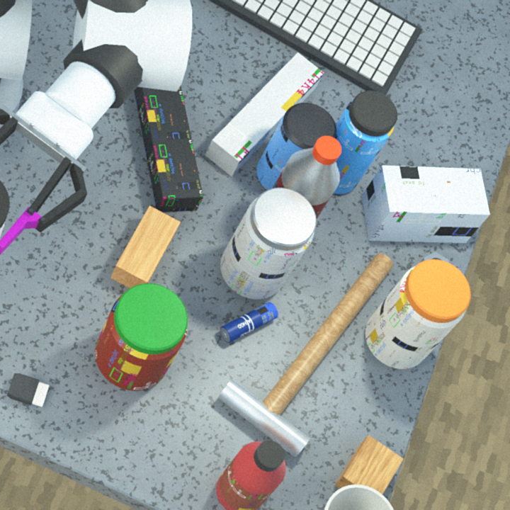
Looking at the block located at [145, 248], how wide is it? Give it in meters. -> 0.04 m
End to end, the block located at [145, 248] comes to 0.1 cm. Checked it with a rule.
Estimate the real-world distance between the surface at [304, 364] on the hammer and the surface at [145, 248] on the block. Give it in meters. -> 0.23 m
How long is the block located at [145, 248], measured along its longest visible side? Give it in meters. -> About 0.1 m, going by the photo. Is 0.1 cm a typo?
